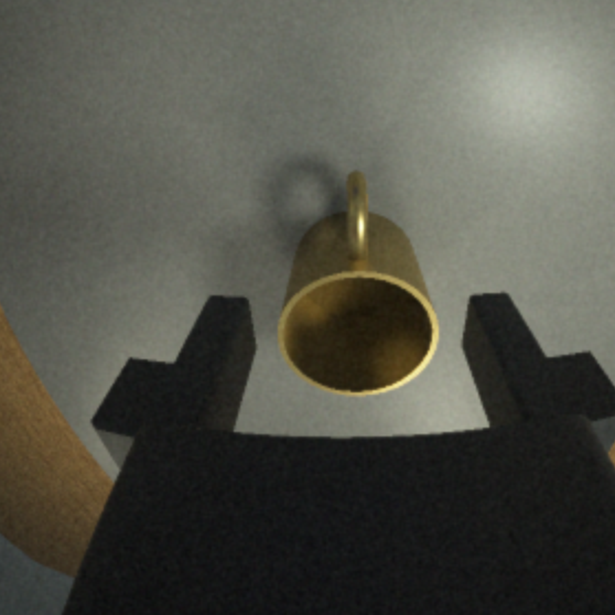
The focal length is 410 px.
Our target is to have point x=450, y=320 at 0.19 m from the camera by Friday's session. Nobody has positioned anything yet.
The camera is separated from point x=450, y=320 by 0.29 m.
